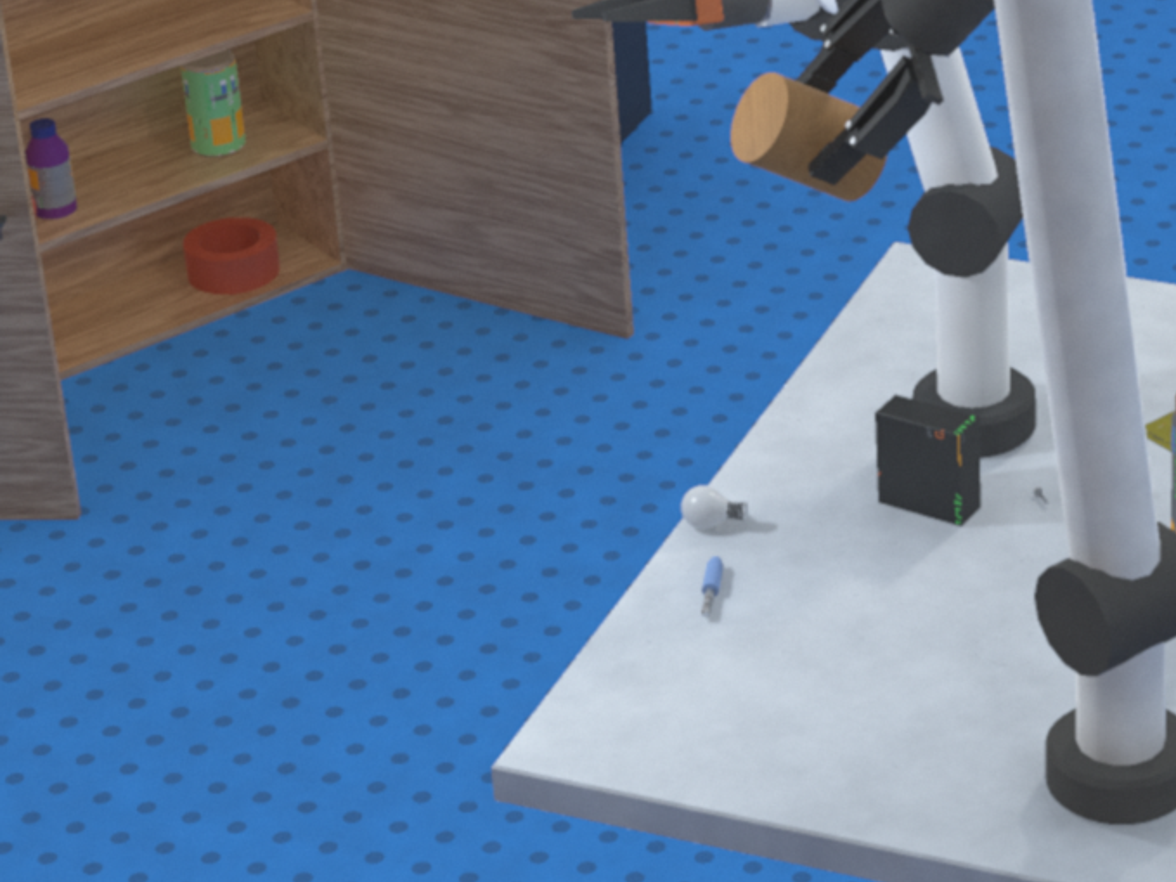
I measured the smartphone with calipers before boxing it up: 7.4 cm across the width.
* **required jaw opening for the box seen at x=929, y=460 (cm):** 8
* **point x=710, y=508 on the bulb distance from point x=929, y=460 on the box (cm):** 16
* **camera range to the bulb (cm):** 266
